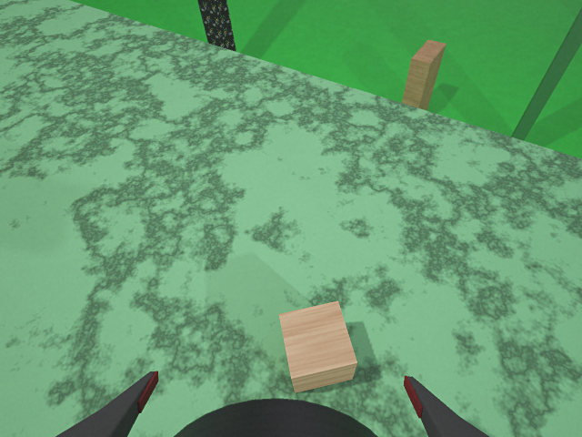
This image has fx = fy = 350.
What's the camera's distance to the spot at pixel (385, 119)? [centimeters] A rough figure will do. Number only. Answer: 46
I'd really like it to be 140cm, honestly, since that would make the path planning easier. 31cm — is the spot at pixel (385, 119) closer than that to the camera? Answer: Nope.
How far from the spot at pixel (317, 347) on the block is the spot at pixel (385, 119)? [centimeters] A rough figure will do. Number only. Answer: 32
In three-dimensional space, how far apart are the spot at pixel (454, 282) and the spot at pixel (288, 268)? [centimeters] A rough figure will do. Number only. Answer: 15
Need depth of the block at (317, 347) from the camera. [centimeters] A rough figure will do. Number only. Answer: 24
